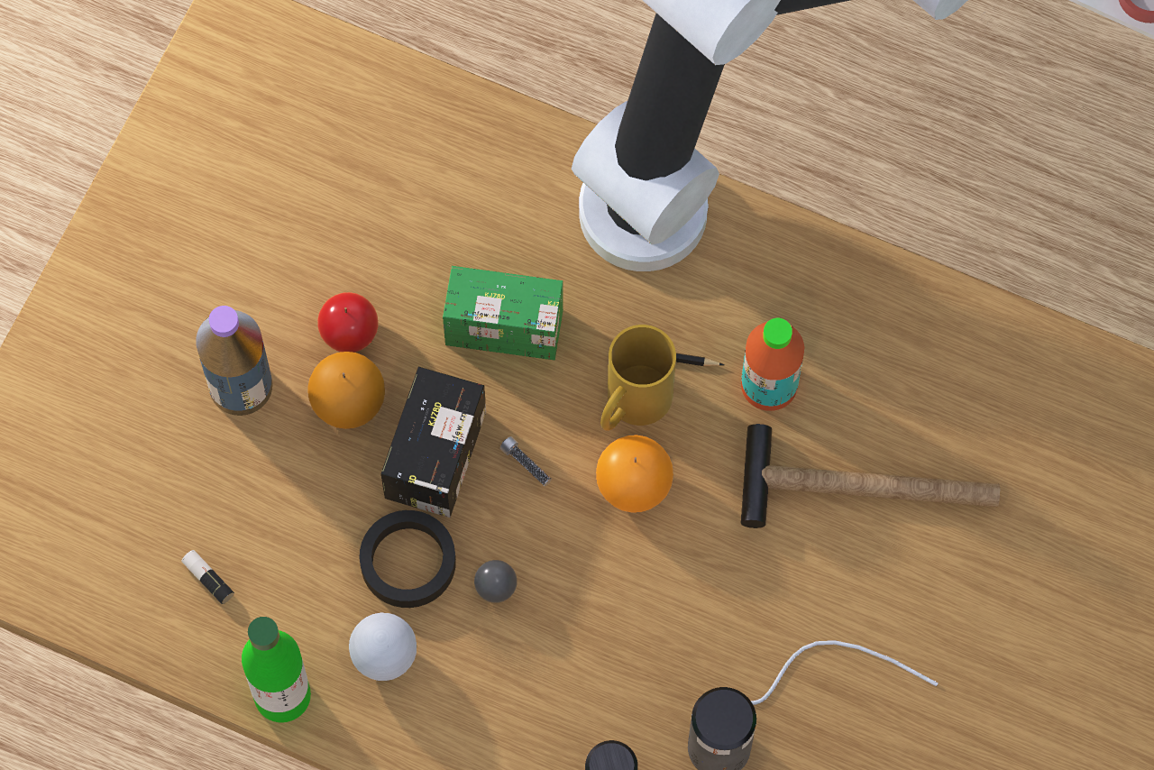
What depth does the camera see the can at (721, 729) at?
~323 centimetres
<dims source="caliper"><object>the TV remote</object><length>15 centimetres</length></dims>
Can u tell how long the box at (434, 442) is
~15 centimetres
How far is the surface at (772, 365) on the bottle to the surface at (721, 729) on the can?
~40 centimetres
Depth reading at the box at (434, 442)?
~339 centimetres
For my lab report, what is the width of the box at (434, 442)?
~8 centimetres
